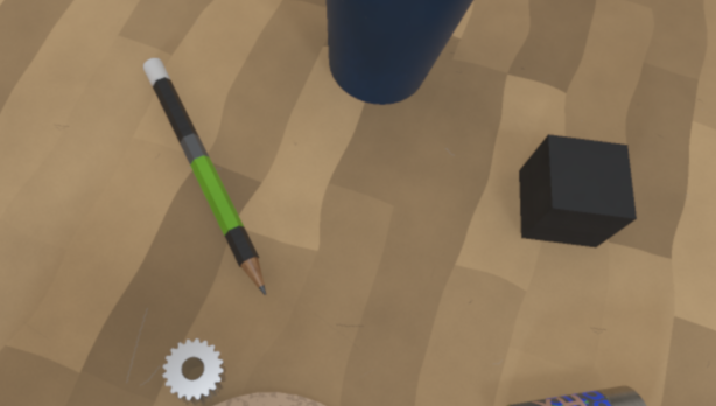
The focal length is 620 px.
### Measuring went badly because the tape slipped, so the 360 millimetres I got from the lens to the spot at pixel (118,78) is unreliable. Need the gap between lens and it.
307 millimetres

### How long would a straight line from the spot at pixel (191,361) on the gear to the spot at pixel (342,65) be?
152 millimetres

